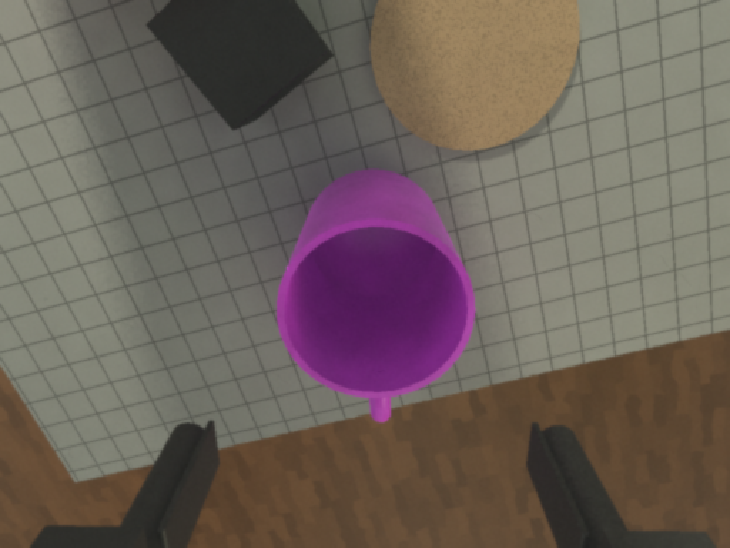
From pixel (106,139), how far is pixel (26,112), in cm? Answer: 4.2 cm
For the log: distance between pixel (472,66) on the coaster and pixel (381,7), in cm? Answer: 5.3 cm
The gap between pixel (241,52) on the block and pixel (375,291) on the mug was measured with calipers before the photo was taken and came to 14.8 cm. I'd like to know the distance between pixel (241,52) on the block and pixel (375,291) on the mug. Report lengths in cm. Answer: 14.8 cm
